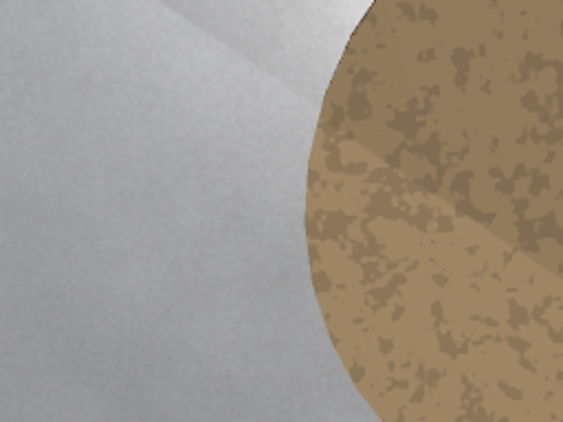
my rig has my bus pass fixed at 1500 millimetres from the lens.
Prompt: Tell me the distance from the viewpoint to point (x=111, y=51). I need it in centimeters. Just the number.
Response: 14.4

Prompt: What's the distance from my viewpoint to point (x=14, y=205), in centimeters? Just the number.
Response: 15.1

